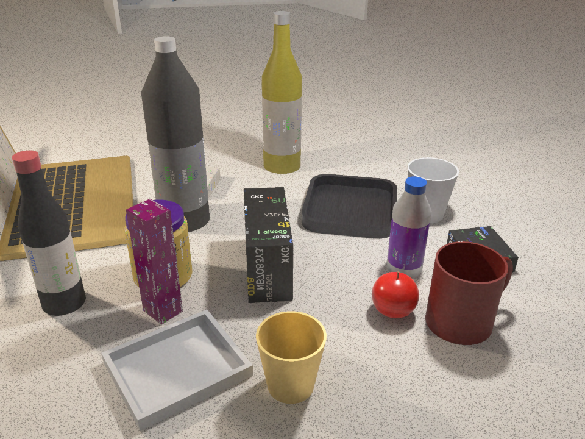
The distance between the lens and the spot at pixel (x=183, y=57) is 1.79 m.
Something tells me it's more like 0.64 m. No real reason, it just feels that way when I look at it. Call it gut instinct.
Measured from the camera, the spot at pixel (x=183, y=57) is 1.79 m away.
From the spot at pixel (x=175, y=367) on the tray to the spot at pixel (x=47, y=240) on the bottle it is 0.23 m.
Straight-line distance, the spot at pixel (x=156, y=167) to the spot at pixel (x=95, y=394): 0.37 m.
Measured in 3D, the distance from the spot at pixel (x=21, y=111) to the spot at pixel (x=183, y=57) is 0.54 m.
